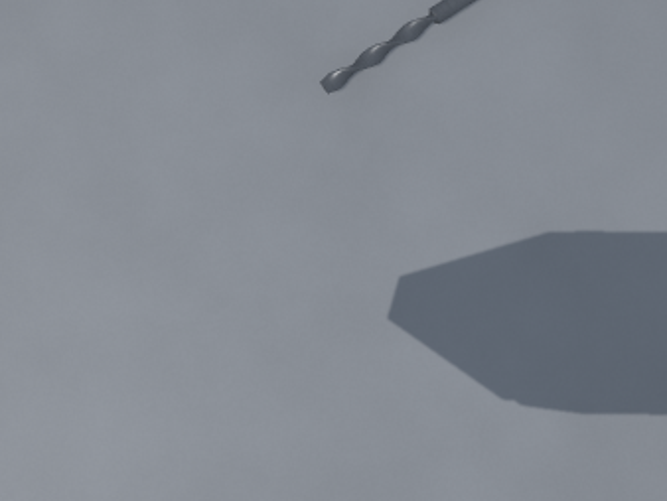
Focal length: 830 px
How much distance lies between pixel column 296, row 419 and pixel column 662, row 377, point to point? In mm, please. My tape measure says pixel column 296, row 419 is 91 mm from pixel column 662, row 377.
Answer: 91 mm.
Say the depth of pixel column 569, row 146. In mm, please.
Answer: 210 mm.
